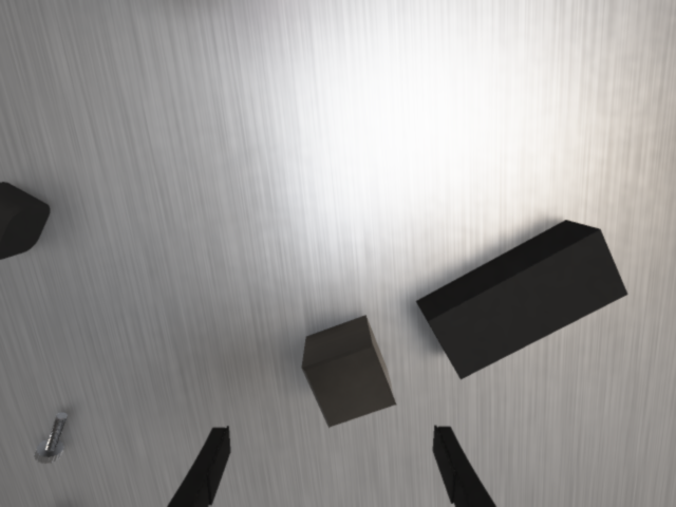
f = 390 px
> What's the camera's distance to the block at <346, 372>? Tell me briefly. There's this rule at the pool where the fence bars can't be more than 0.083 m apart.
Approximately 0.199 m.
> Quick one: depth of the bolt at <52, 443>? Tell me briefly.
0.24 m from the camera.
